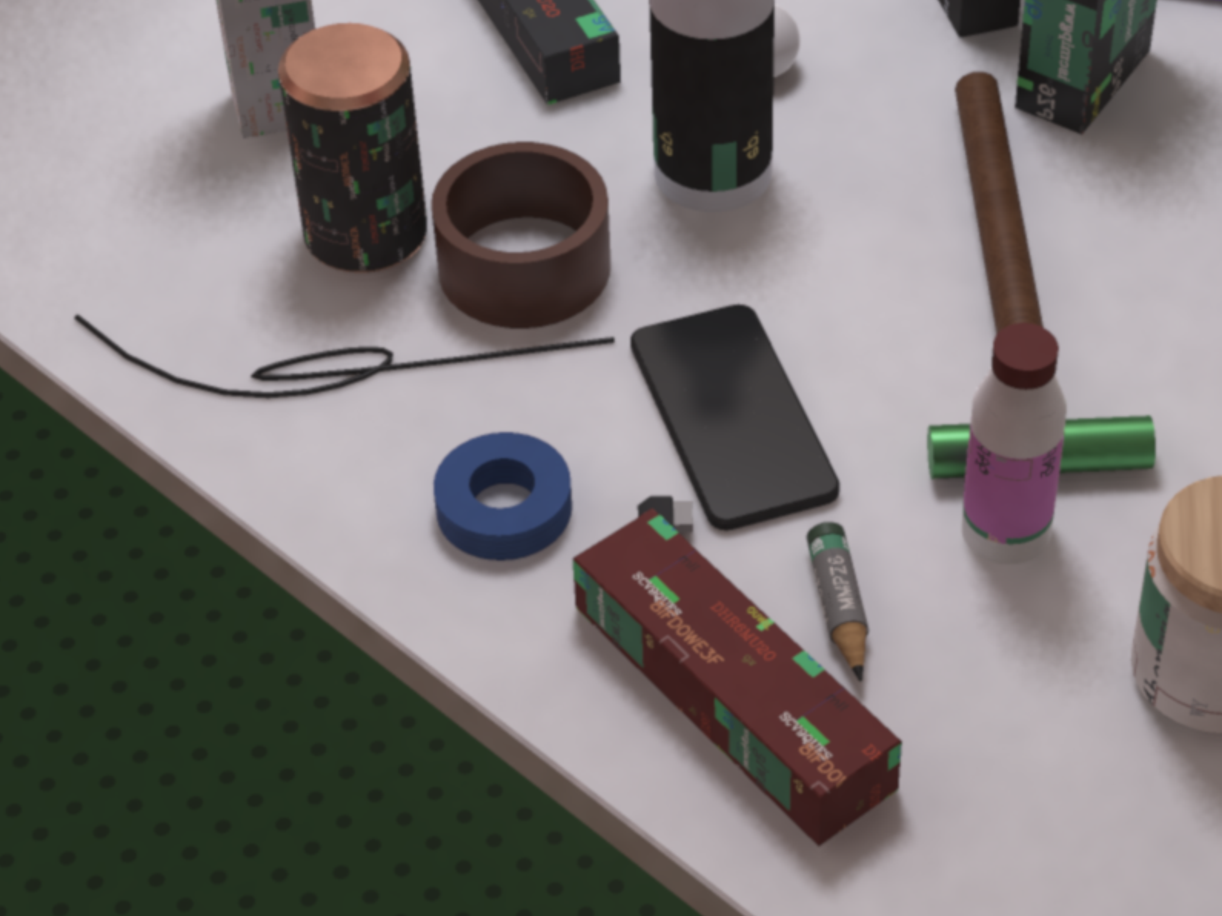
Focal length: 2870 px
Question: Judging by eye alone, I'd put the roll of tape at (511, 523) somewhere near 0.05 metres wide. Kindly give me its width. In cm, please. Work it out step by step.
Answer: Depth ≈ 138.4 cm
Endpoints: (435, 500), (570, 491)
Apparent span = sqrt((570 - 435)^2 + (500 - 491)^2) = 135 px
Real span = depth * apparent span / focal length = 138.4 * 135 / 2870 = 6.5 cm
